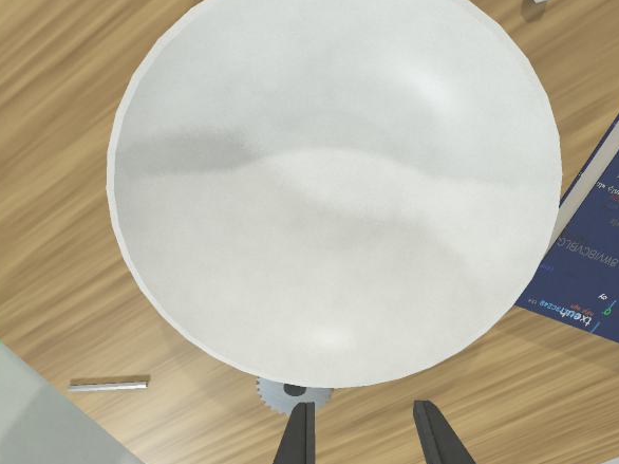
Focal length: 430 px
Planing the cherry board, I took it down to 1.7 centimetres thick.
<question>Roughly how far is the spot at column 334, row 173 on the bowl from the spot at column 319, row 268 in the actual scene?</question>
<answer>about 5 centimetres</answer>
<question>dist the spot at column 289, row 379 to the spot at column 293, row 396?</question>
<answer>about 4 centimetres</answer>
